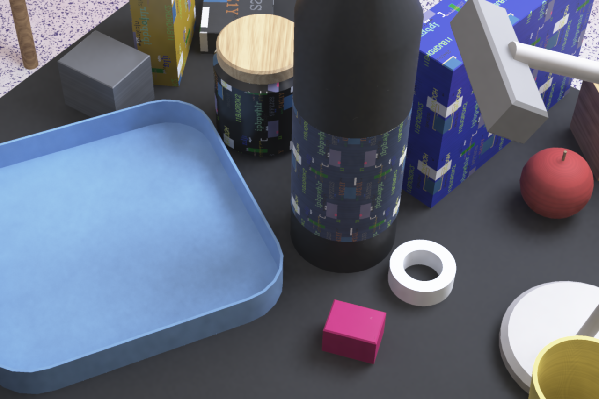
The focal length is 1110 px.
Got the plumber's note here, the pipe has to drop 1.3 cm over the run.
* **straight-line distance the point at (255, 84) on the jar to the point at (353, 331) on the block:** 22.8 cm
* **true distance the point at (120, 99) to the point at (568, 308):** 42.2 cm
